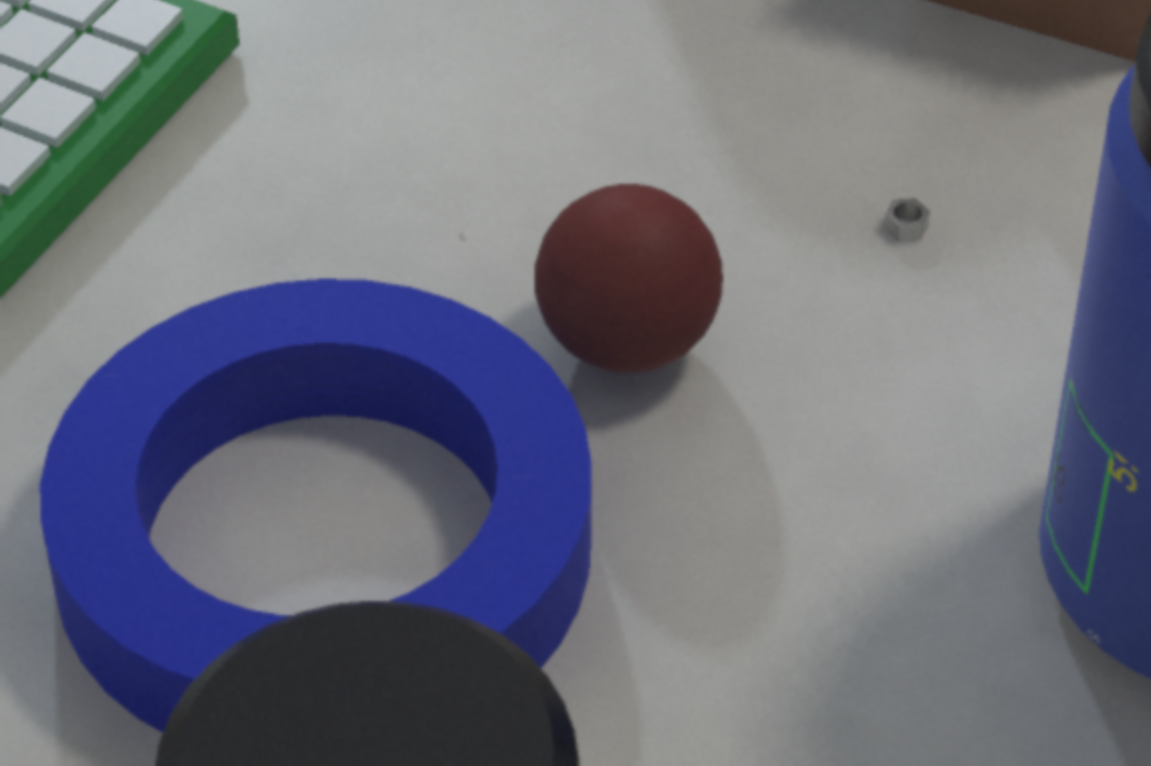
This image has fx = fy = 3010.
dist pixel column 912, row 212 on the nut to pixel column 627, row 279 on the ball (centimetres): 10
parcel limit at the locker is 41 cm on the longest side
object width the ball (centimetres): 4
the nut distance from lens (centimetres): 72
